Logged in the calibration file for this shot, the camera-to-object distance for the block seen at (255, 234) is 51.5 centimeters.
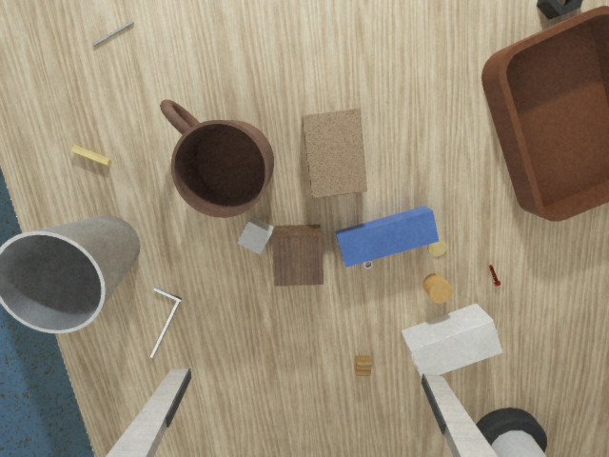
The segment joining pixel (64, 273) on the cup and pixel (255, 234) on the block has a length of 25.9 centimeters.
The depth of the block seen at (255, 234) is 51.5 centimeters.
